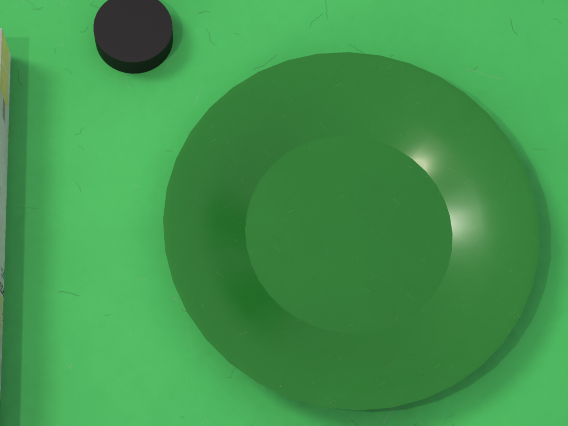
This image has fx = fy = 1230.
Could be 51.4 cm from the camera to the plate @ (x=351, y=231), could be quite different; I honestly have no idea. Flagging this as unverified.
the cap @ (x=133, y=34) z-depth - 57.7 cm
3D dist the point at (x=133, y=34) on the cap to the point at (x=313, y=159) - 10.3 cm
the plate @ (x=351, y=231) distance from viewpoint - 56.1 cm
